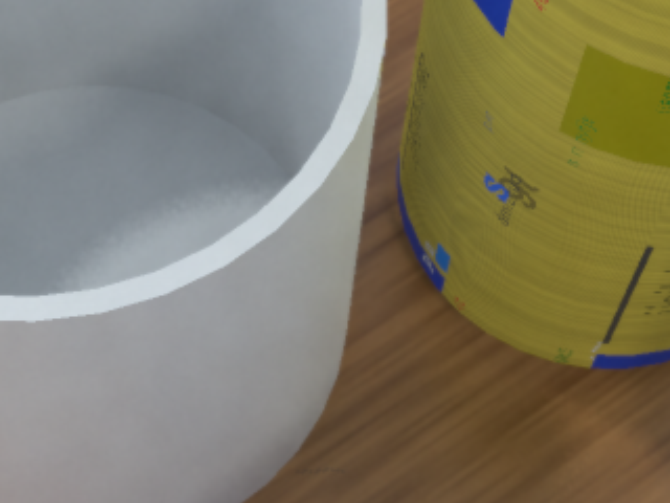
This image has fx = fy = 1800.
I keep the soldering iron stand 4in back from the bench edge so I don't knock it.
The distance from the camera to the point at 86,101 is 12in.
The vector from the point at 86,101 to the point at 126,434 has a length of 4in.
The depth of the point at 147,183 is 12in.
